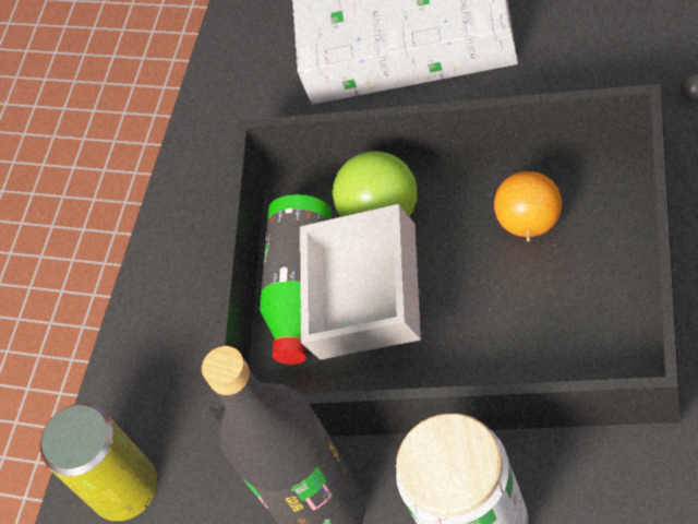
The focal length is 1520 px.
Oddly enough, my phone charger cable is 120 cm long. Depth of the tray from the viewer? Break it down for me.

Actual span: about 10.2 cm
Endpoints: (301, 284), (417, 278)
Span in pixels = sqrt((417 - 301)^2 + (284 - 278)^2) = 116 px
Distance = focal length * actual span / span in pixels = 1520 * 10.2 / 116 = 133.7 cm
